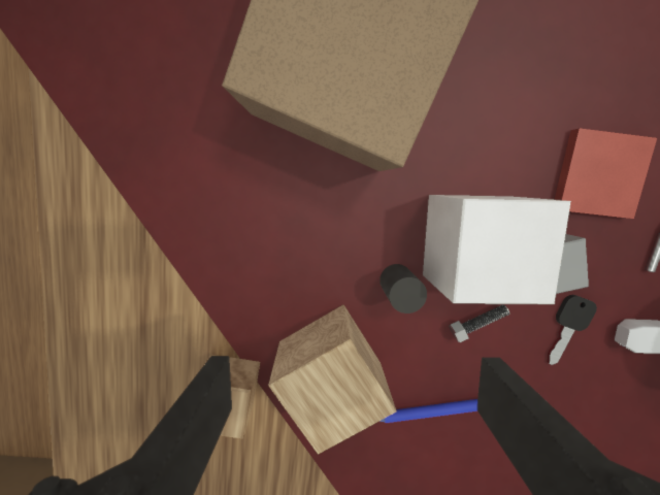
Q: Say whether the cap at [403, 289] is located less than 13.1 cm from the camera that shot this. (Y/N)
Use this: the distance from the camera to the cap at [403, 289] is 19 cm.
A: N
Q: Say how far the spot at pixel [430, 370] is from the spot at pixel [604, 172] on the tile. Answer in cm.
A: 17
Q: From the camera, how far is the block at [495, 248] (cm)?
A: 16.4
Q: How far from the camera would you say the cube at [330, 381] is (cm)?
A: 17.8
